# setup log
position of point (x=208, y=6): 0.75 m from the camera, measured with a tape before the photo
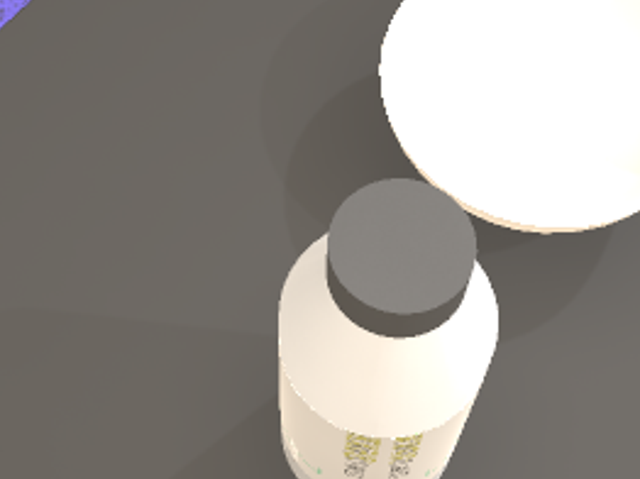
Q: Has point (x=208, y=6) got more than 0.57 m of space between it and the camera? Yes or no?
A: Yes
